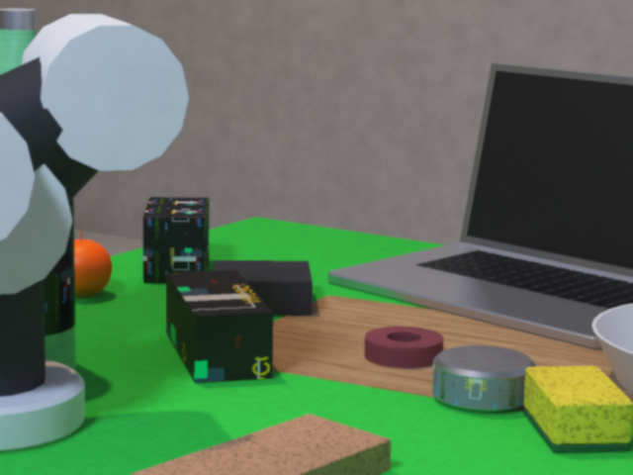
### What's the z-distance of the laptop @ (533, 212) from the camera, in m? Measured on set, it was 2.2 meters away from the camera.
2.2 meters

